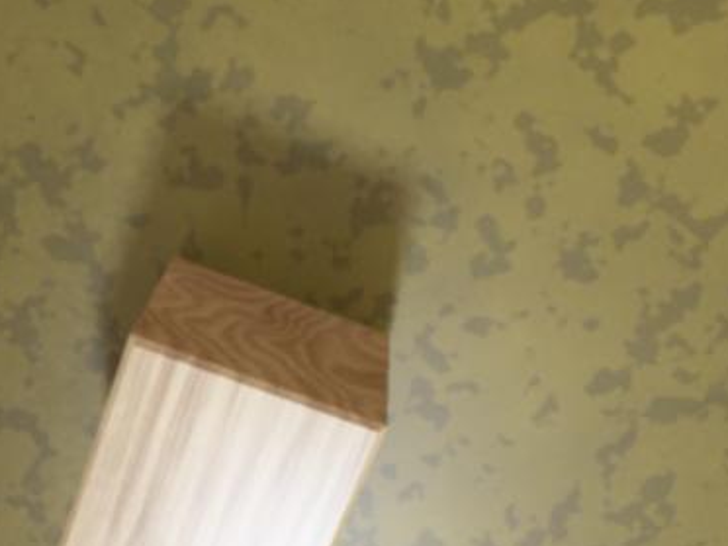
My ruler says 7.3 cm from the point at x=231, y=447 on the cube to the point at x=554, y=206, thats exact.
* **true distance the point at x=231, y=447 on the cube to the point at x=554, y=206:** 7.3 cm
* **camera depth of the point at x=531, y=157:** 22 cm
